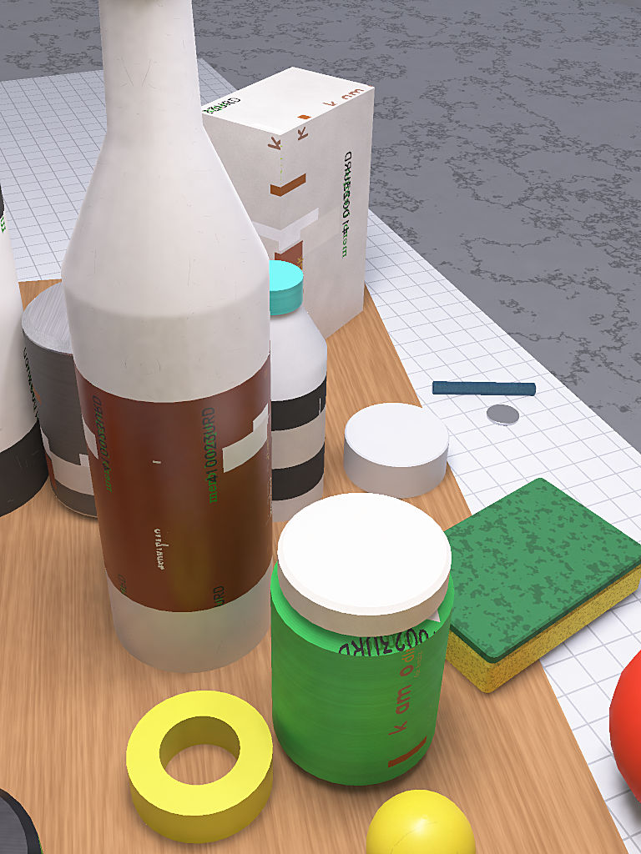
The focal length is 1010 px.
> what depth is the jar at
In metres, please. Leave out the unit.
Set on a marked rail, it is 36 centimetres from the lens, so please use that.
0.36
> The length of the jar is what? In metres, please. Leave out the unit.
0.118
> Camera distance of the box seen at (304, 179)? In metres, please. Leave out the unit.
0.59
